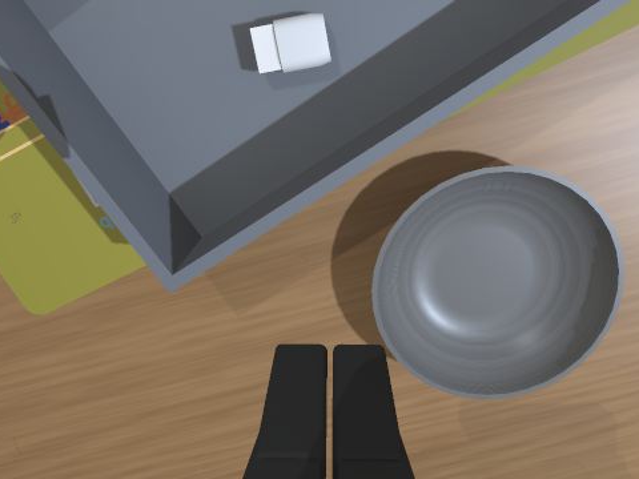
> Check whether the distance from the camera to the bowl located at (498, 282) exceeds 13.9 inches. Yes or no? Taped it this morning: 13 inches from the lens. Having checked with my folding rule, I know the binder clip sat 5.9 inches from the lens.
no
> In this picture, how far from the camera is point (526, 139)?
12.1 inches
